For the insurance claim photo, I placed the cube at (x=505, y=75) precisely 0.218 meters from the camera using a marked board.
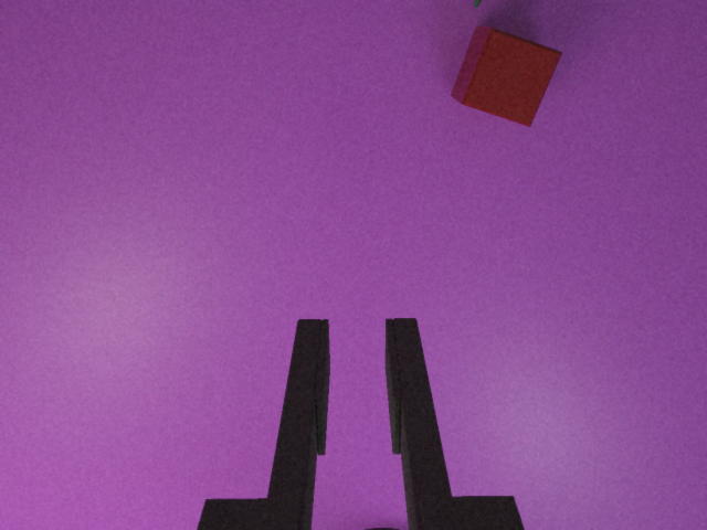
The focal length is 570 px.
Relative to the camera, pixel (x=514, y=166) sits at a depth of 0.262 meters.
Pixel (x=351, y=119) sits 0.253 meters from the camera.
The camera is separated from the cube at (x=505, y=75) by 0.218 meters.
